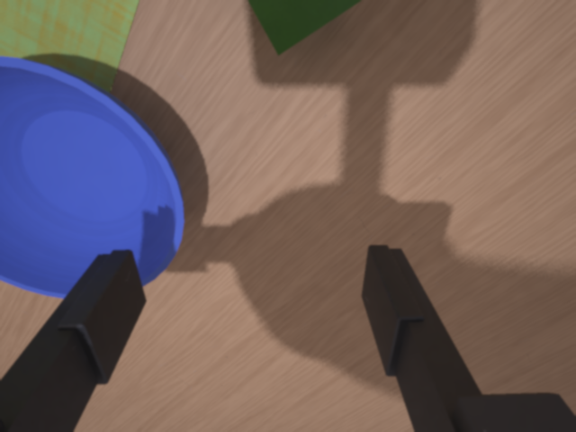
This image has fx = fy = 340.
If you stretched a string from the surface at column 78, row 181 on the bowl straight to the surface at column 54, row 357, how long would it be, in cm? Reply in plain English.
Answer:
About 10.7 cm apart.
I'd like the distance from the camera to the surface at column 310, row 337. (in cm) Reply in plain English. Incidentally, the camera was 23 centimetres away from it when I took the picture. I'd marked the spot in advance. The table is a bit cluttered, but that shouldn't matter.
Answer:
The stated value is 23 cm.
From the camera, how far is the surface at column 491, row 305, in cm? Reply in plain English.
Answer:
The camera is 21.8 cm from the surface at column 491, row 305.
